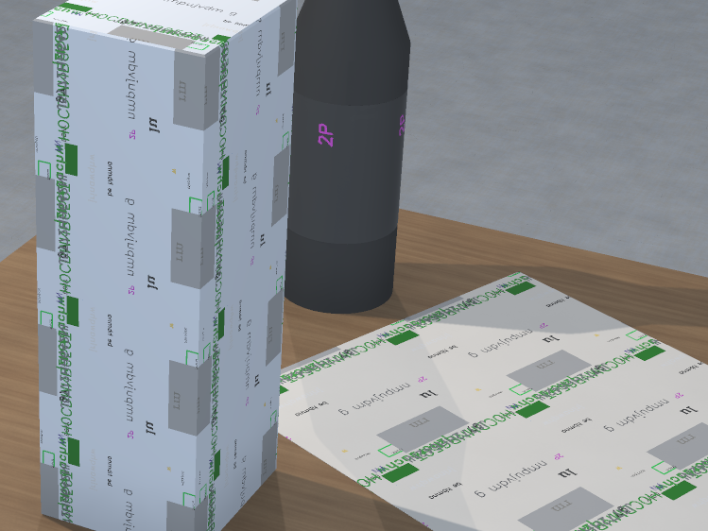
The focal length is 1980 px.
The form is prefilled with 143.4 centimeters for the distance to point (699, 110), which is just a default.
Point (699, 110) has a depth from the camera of 292.1 centimeters.
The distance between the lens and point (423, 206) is 256.8 centimeters.
